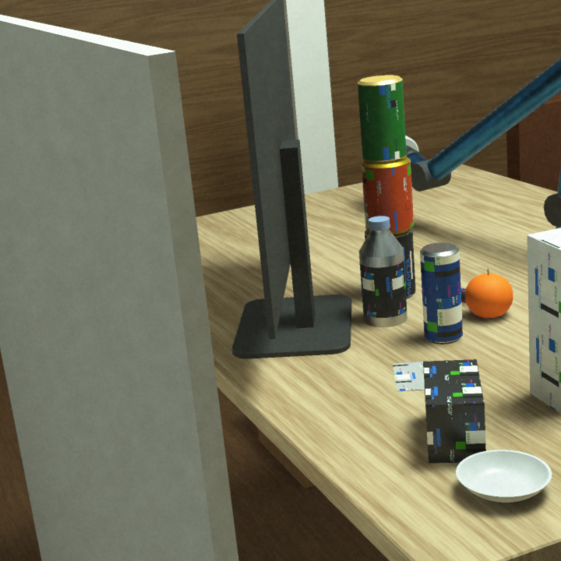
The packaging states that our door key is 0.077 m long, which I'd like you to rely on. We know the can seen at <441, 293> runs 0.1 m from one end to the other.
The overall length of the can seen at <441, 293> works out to 0.1 m.
